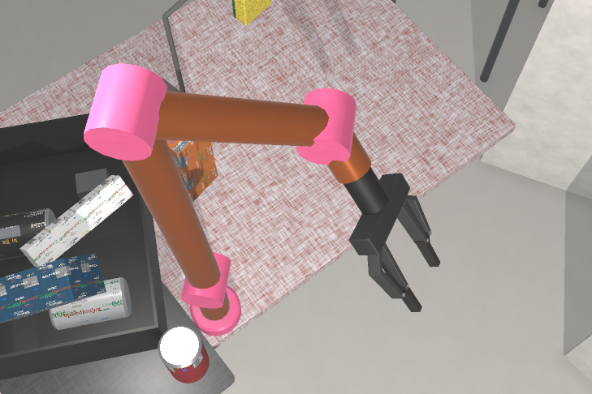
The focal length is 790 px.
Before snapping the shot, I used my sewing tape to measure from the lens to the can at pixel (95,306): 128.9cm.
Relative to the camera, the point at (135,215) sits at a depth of 142.2cm.
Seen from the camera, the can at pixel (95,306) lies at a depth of 128.9cm.
